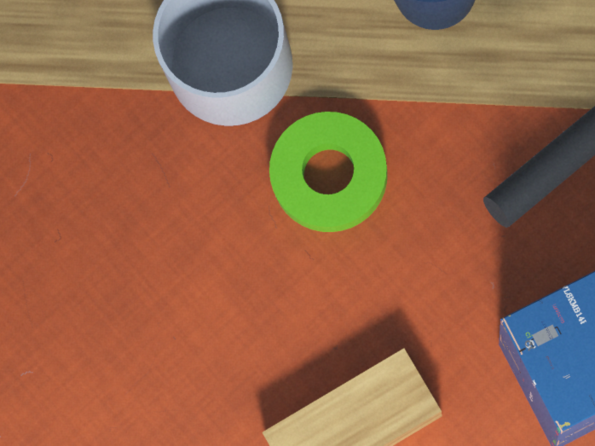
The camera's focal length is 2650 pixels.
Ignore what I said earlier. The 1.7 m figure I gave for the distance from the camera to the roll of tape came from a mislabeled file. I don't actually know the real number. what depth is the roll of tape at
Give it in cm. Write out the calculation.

Physical size ≈ 7.1 cm
Endpoints: (274, 190), (384, 153)
Size in the image = √((384 - 274)² + (190 - 153)²) = 116 px
Depth = focal length × physical size / size in the image = 2650 × 7.1 / 116 = 162.2 cm
